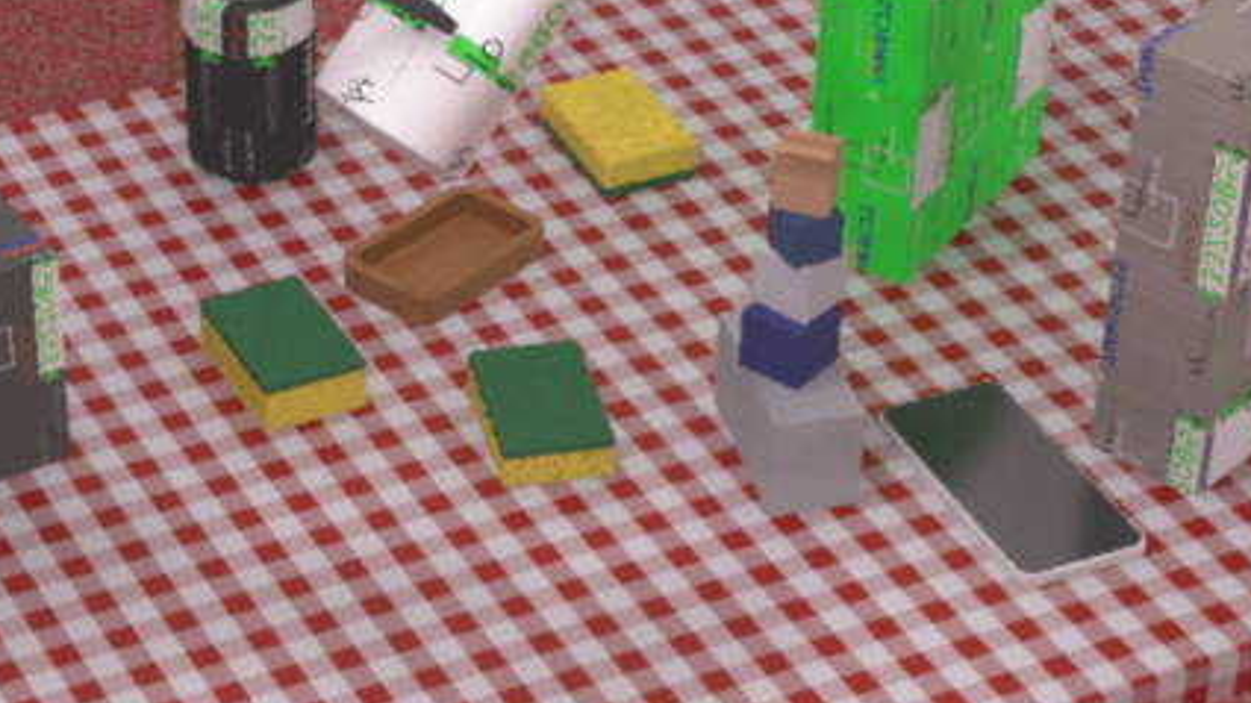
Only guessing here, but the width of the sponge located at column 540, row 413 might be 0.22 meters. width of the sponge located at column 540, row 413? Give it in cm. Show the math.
Distance from the camera: about 192.1 cm
Edges: (481, 420), (601, 405)
Size in pixels = sqrt((601 - 481)^2 + (420 - 405)^2) = 121 px
Focal length: about 3840 px
Actual size = distance from the camera * size in pixels / focal length = 192.1 * 121 / 3840 = 6.1 cm
